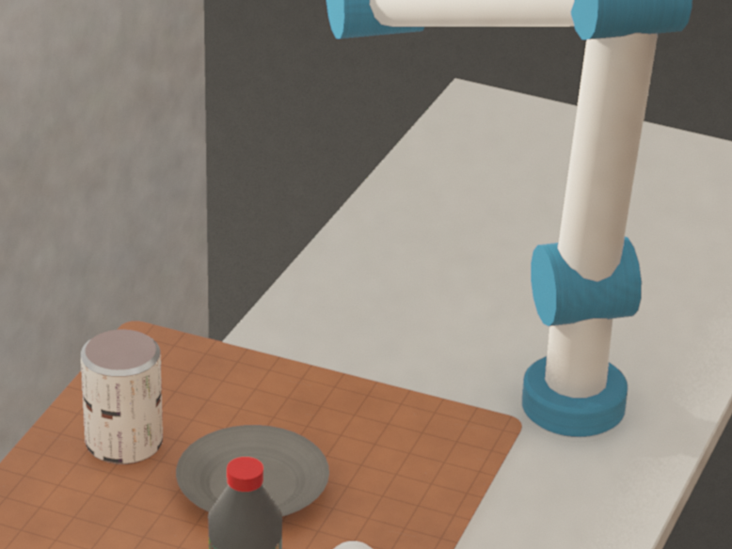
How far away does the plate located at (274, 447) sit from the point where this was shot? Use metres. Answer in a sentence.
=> It's 2.11 meters away.
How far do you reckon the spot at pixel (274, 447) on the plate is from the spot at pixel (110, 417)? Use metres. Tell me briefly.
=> Somewhere around 0.16 meters.
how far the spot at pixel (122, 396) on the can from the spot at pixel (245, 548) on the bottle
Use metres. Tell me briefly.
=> Around 0.28 meters.
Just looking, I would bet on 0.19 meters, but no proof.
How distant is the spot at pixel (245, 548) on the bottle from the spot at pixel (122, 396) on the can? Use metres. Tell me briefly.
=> Somewhere around 0.28 meters.
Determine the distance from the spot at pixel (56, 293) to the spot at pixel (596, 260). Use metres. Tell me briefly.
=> Just about 0.87 meters.
